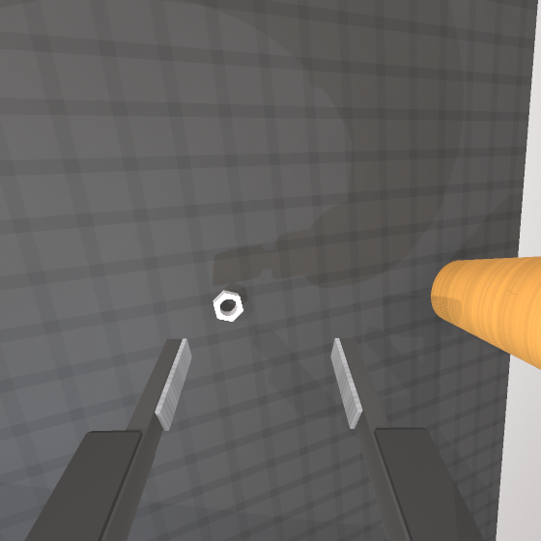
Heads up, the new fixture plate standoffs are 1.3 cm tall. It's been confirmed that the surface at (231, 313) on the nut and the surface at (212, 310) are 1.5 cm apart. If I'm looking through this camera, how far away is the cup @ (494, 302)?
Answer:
17.4 cm
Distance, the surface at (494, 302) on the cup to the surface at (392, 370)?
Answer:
10.5 cm
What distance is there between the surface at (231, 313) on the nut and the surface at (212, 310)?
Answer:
1.5 cm
